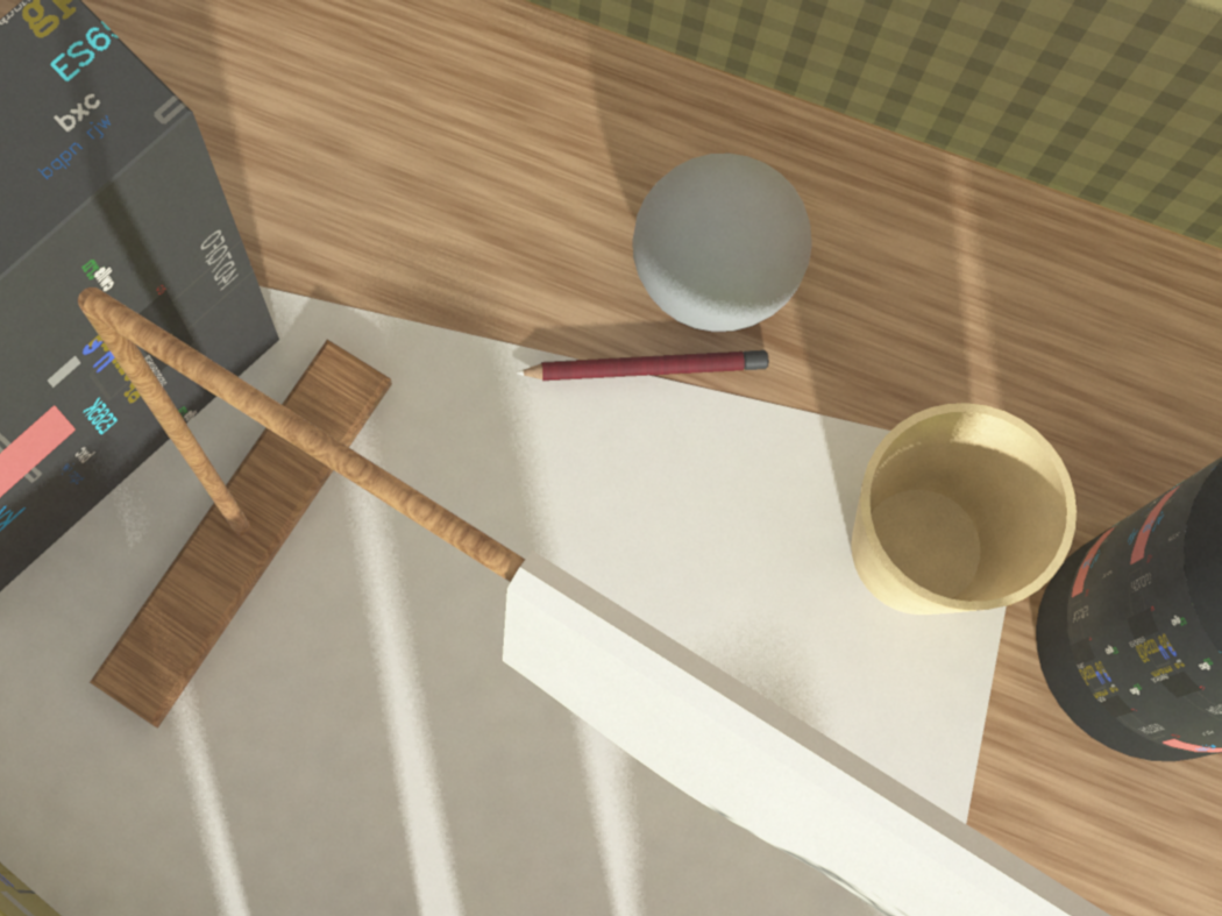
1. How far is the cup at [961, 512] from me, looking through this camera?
about 702 mm
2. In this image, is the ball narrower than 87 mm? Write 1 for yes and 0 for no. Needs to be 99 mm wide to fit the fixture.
1
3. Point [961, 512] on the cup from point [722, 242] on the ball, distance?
about 141 mm
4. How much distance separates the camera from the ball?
about 669 mm
